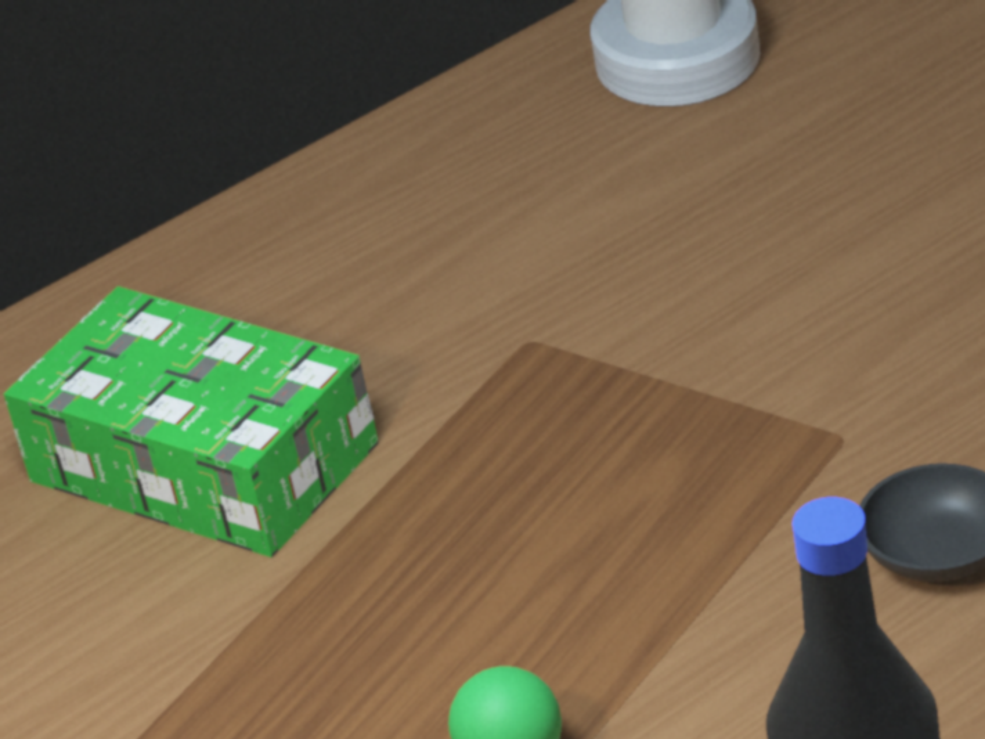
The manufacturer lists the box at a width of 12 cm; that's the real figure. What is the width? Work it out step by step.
Physical size = 12.0 cm (from the question)
So the width is 12.0 cm.
